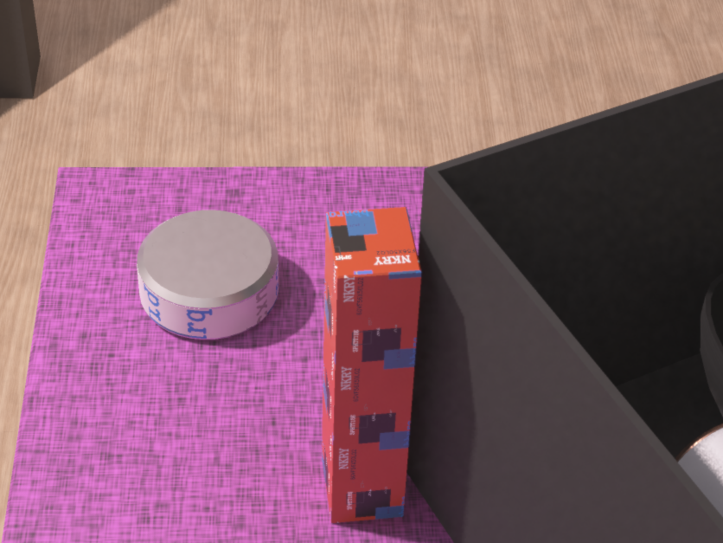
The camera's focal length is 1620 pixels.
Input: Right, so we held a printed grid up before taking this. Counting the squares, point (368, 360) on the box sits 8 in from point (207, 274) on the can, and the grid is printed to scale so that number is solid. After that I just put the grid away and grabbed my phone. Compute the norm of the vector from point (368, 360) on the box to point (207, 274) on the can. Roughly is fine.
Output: 8 in
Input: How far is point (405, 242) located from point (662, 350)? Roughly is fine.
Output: approximately 10 in
